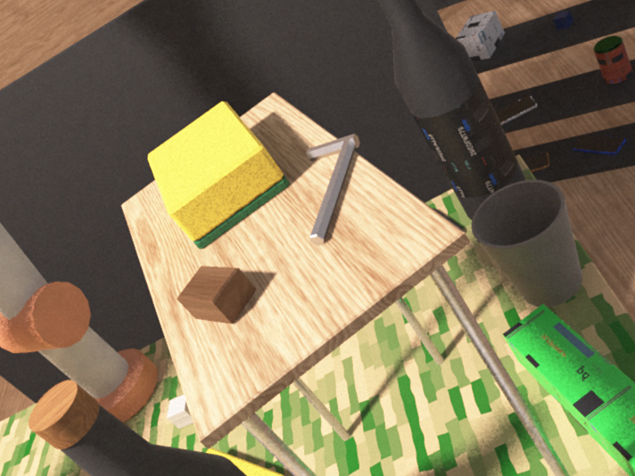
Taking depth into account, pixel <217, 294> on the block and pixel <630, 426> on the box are 31.7 cm apart.
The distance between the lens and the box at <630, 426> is 47.4 cm.
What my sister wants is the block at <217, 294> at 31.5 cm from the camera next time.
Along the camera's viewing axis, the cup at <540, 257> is 58.3 cm out.
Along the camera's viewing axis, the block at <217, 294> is 32.6 cm out.
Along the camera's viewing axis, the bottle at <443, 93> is 65.7 cm out.
